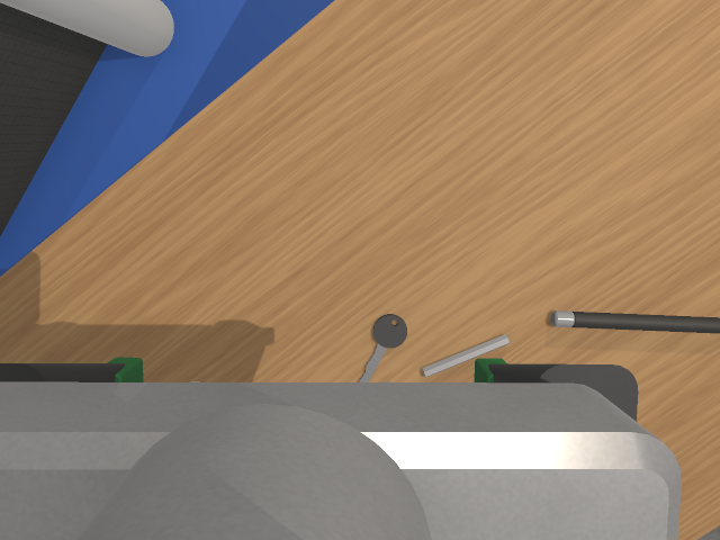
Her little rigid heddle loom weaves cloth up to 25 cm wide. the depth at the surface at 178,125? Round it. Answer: 98 cm
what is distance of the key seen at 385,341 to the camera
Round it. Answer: 35 cm
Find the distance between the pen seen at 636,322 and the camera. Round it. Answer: 35 cm
